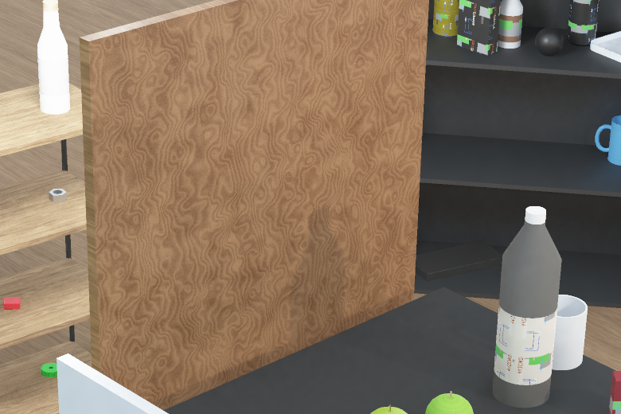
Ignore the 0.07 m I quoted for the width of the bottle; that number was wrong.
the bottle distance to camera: 2.99 m.
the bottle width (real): 0.09 m.
